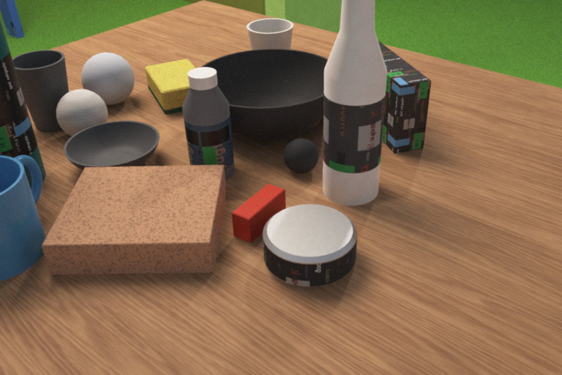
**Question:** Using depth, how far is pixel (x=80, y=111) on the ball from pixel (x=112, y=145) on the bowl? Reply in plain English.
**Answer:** Pixel (x=80, y=111) on the ball and pixel (x=112, y=145) on the bowl are 5.5 cm apart.

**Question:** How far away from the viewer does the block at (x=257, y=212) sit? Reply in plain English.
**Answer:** In camera coordinates, the block at (x=257, y=212) has a depth of 56 cm.

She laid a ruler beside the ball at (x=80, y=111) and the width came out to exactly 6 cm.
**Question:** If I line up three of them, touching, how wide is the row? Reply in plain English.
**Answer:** Going by the figure you gave, it's 18 cm.

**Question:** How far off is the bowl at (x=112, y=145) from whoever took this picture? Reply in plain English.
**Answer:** The bowl at (x=112, y=145) has a depth from the camera of 72.9 cm.

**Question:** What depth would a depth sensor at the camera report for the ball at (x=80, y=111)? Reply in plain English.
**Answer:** The depth of the ball at (x=80, y=111) is 72 cm.

